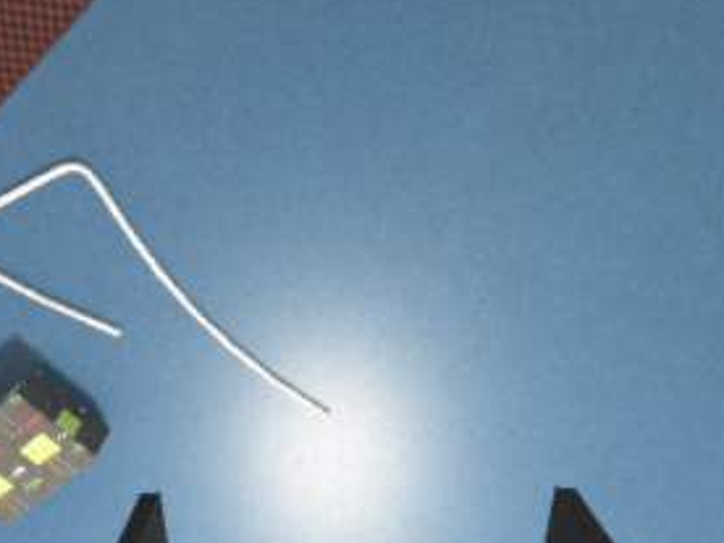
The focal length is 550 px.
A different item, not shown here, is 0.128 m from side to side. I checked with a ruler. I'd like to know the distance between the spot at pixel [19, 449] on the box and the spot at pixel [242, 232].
~0.242 m
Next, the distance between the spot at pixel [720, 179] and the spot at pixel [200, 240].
~0.366 m
